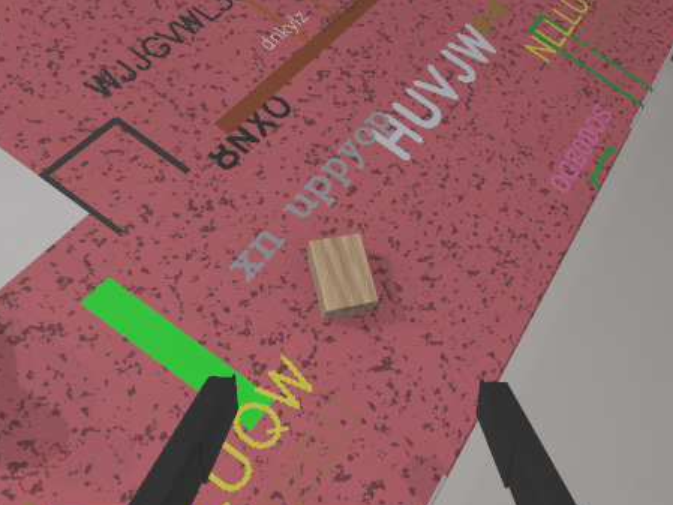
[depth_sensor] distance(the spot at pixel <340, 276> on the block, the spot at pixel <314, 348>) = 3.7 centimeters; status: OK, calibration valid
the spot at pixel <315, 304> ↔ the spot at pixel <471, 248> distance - 9.5 centimeters
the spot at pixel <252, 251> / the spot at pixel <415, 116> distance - 13.5 centimeters
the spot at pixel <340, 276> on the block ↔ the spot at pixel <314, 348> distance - 3.7 centimeters
